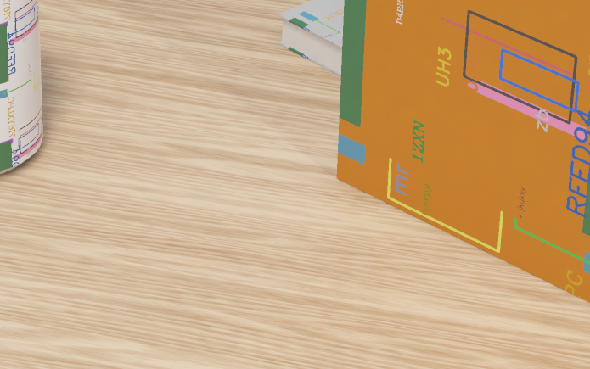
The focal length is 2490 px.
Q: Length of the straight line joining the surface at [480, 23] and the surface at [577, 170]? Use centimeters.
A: Approximately 8.1 cm
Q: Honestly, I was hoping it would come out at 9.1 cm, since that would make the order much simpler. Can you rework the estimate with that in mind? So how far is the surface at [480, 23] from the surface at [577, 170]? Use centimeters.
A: Approximately 8.1 cm
